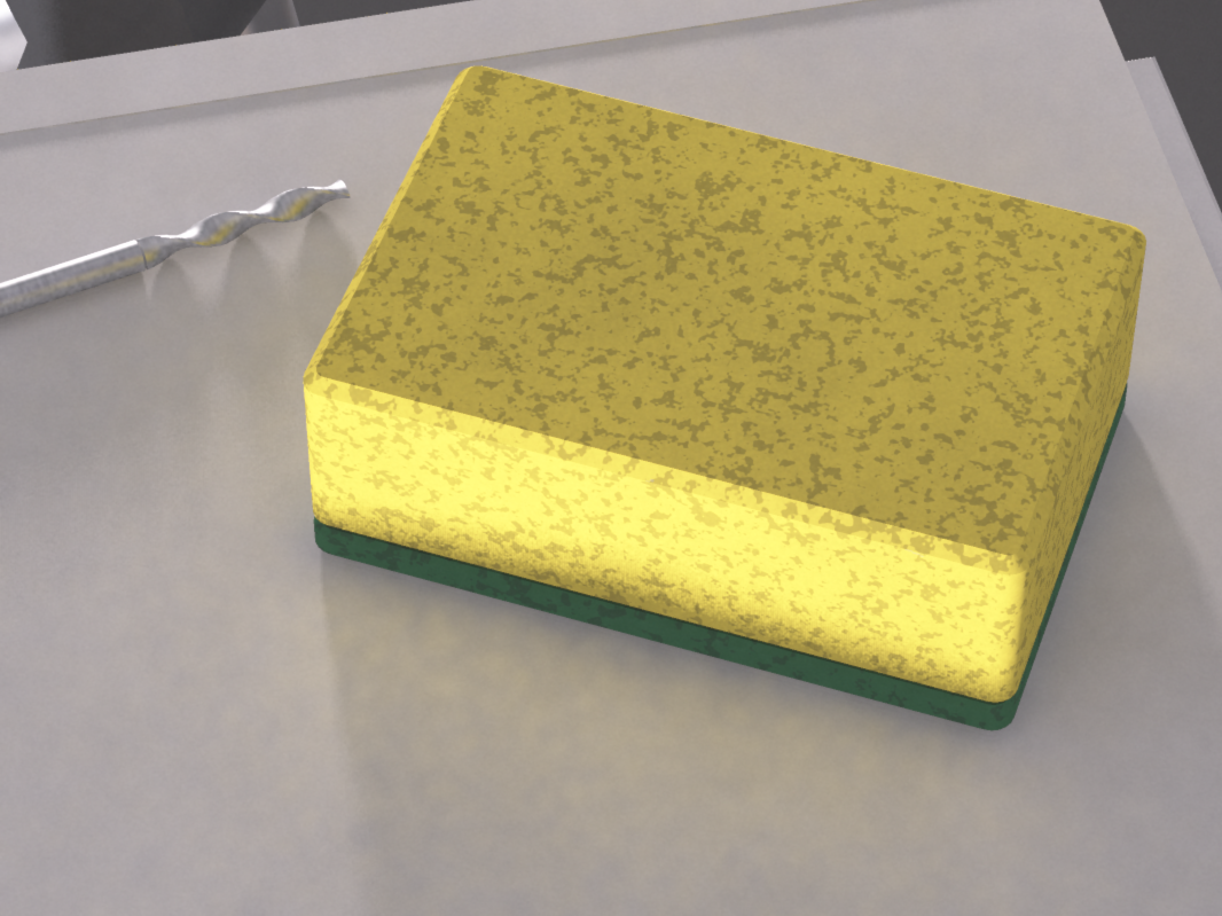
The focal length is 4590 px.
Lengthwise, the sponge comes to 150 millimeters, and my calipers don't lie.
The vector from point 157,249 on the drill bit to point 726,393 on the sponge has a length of 147 millimeters.
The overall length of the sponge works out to 150 millimeters.
